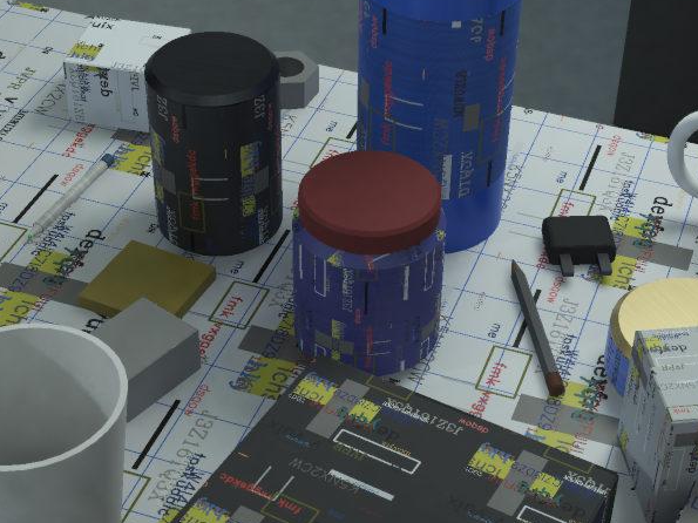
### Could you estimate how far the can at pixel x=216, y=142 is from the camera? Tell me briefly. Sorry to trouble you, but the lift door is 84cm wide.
About 83.2cm from the camera.

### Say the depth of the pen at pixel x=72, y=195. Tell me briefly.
Estimated at 92cm.

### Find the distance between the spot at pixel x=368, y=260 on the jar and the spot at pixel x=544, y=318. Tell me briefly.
13.9cm

